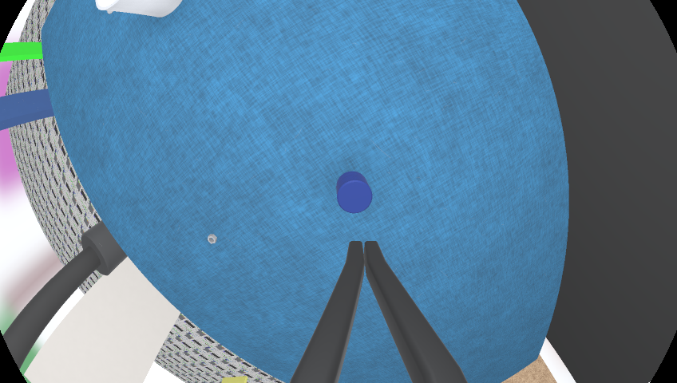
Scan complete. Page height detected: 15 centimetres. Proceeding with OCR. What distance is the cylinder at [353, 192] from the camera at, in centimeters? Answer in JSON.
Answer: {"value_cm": 18.6}
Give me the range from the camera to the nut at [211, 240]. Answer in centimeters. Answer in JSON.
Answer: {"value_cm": 23}
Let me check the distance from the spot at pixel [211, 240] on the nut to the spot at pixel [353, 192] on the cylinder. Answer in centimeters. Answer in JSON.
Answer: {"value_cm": 17.3}
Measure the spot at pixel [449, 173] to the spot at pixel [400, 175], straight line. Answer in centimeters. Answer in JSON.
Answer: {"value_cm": 5.4}
